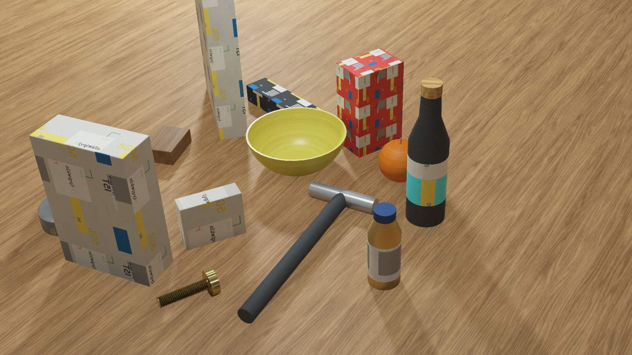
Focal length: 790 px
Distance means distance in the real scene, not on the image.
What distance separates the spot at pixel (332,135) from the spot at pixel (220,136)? 8.1 in
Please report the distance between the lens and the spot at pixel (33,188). 51.8 in
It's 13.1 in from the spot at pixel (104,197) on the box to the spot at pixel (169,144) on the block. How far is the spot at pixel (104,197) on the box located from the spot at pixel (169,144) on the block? 13.1 in
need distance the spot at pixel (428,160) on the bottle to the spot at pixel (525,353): 11.8 in
